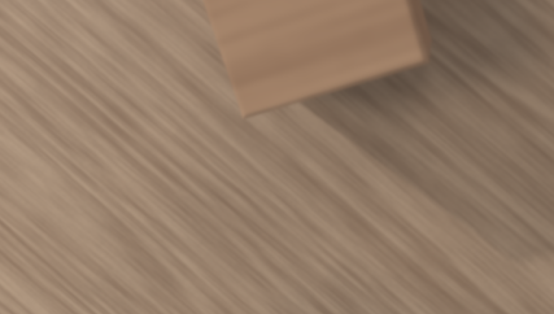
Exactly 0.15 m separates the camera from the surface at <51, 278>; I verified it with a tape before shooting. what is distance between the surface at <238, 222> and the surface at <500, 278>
around 0.044 m
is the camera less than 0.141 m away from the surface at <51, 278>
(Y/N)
N
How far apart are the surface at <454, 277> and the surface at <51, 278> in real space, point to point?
around 0.072 m
